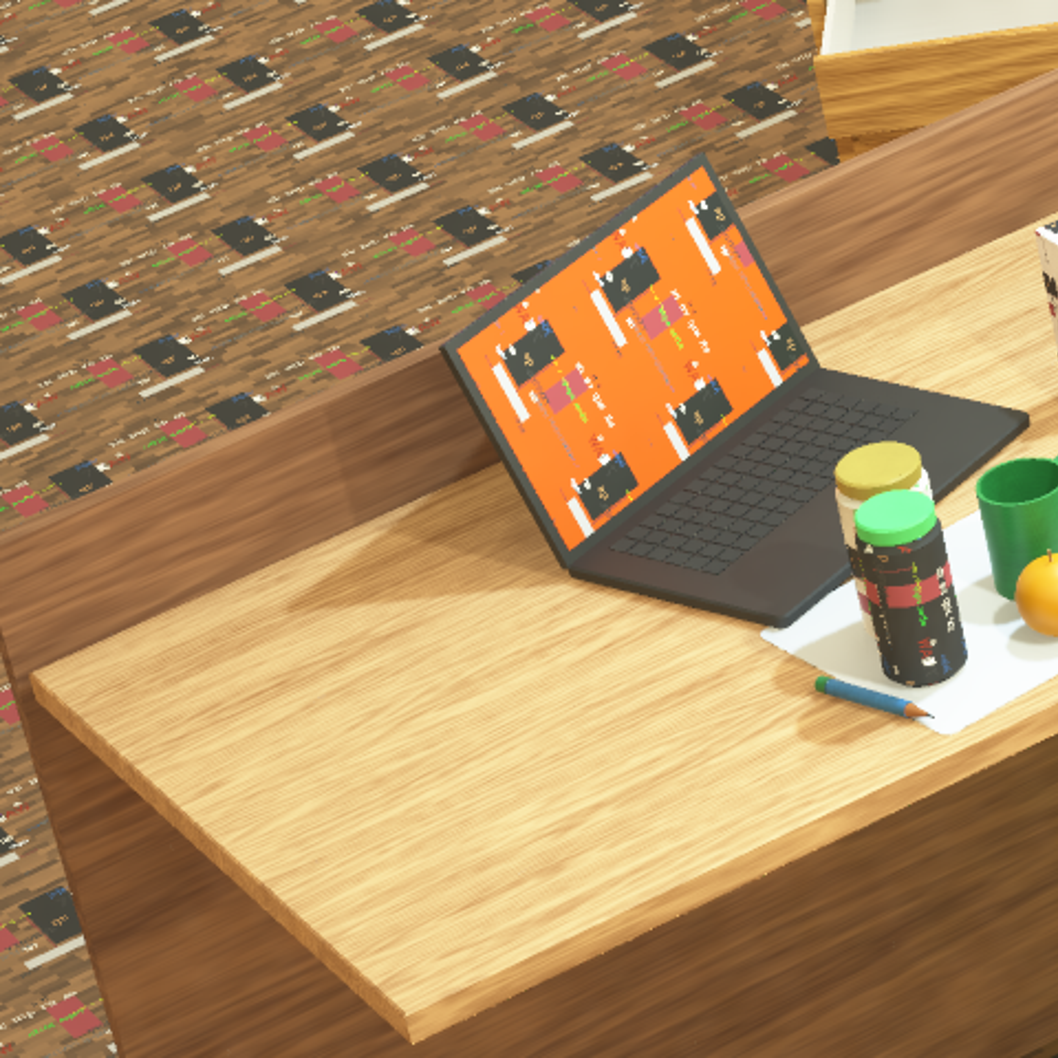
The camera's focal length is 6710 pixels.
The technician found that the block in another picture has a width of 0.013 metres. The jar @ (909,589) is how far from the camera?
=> 5 metres
